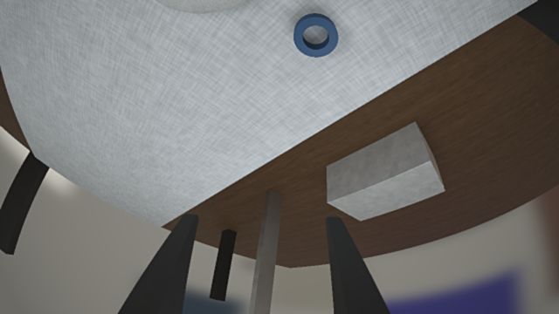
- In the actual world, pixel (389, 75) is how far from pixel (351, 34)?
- 0.085 m
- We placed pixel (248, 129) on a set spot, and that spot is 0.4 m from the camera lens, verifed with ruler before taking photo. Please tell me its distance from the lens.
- 0.4 m
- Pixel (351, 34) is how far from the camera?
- 0.239 m
